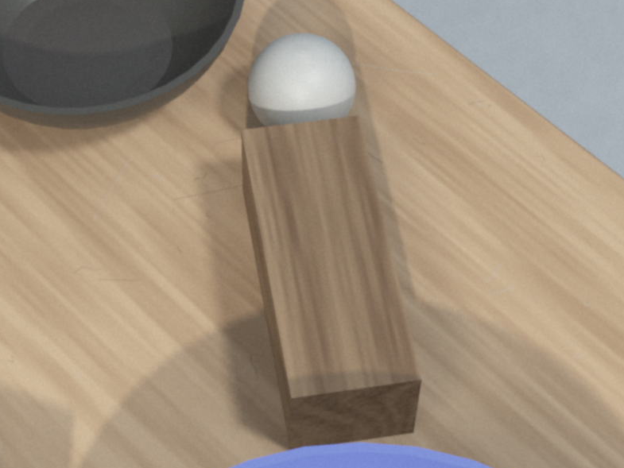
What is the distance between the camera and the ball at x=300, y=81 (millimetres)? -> 608 millimeters
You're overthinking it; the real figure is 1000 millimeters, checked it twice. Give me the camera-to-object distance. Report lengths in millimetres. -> 1000 millimeters
